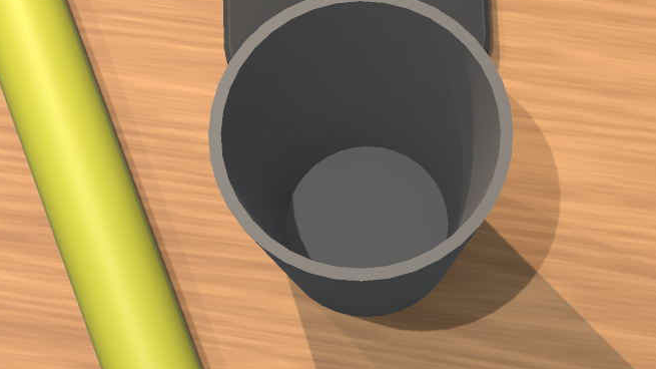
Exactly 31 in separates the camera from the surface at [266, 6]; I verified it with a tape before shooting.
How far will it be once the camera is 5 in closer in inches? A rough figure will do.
26 in
